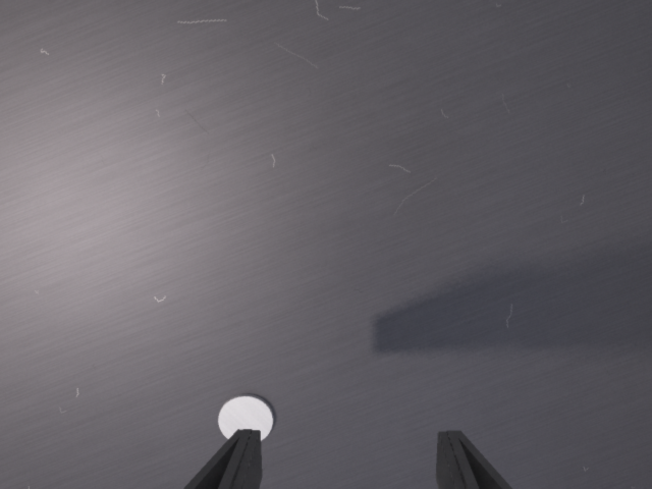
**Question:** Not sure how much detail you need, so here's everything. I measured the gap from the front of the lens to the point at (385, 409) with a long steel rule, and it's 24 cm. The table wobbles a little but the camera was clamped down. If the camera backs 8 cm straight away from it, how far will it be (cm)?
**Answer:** 32 cm

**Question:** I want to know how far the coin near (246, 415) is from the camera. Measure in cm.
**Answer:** 23.7 cm

